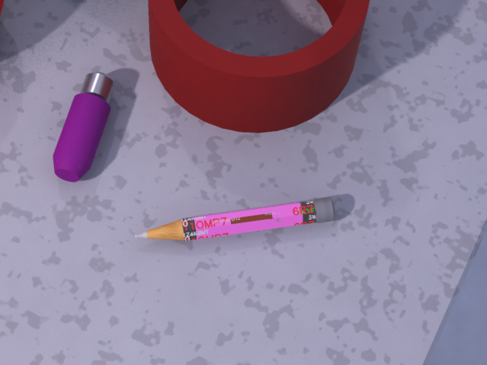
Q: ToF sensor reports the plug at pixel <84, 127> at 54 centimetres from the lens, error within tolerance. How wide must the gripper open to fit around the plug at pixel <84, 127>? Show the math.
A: Distance from the camera = 54.0 cm (from the question)
Opposite edges: (66, 120), (102, 133)
Size in the image = √((102 - 66)² + (133 - 120)²) = 38 px
Focal length ≈ 1240 px
Physical size = distance from the camera × size in the image / focal length = 54.0 × 38 / 1240 = 1.7 cm
